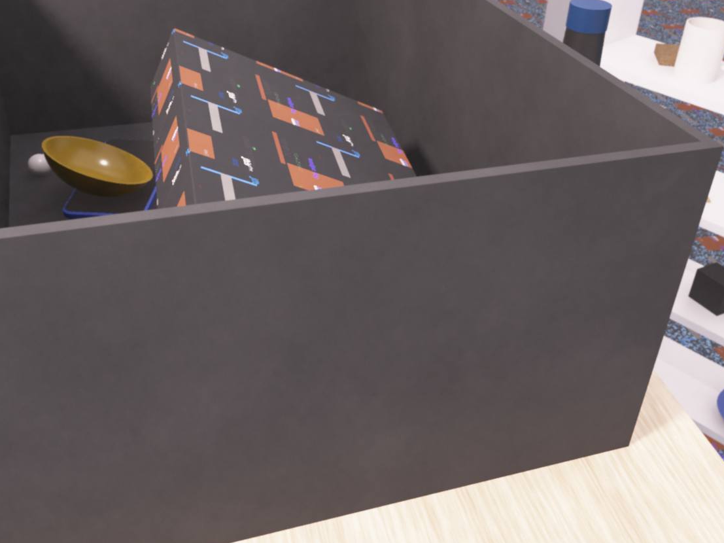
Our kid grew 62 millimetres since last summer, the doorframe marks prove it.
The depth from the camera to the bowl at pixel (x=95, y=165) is 804 millimetres.
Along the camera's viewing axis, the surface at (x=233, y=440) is 430 millimetres out.
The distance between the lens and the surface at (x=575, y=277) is 447 millimetres.
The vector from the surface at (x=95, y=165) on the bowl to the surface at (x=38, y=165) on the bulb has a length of 57 millimetres.
